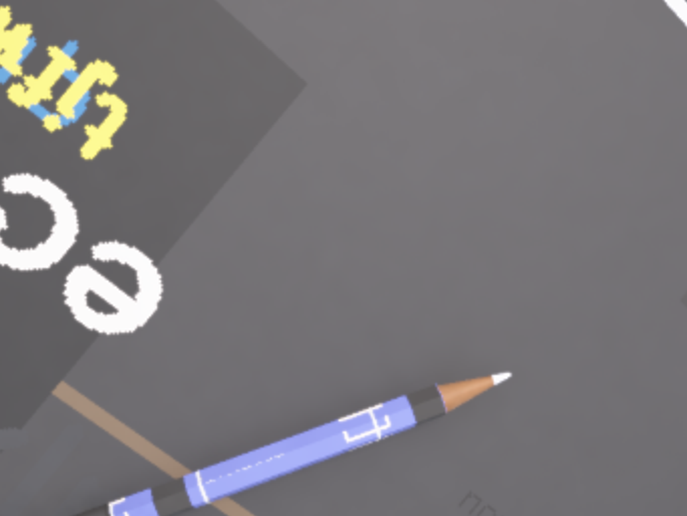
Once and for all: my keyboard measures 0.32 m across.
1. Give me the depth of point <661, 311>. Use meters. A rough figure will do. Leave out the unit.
0.2
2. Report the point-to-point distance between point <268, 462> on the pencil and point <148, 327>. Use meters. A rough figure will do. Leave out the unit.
0.04
